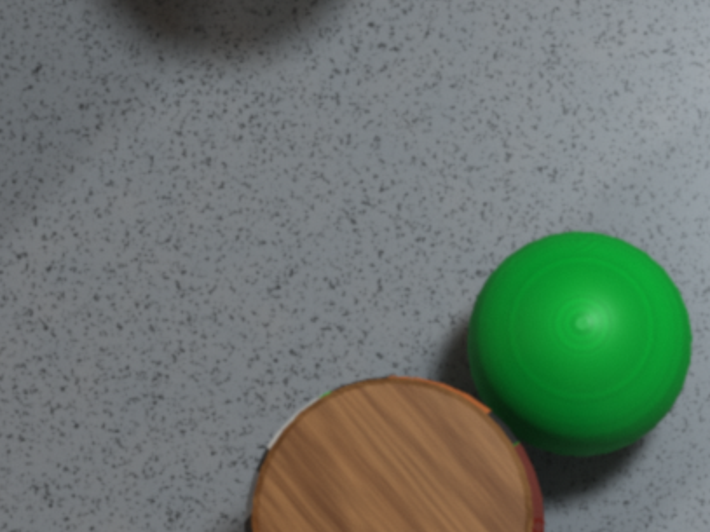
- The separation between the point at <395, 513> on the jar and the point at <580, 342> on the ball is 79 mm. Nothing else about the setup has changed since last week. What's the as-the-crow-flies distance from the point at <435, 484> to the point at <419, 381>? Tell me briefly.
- 28 mm
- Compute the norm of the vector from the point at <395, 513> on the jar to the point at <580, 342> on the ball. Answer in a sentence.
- It's 79 mm, as stated.
